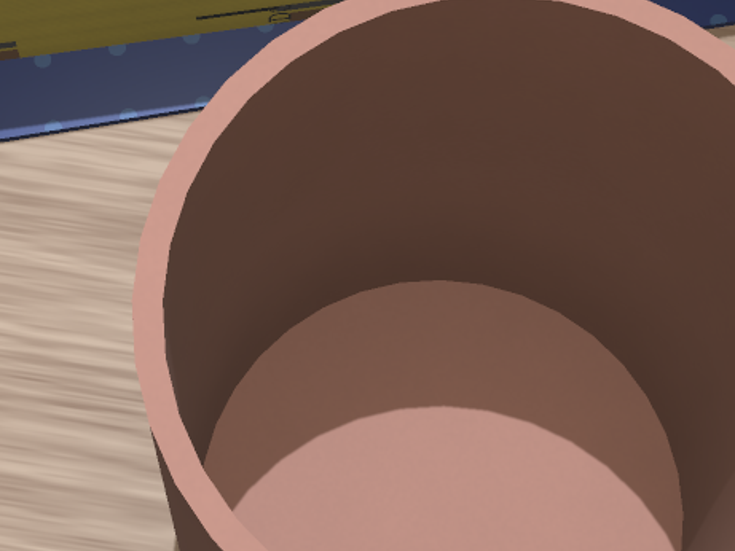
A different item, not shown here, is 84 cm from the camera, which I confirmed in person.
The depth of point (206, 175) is 21 cm.
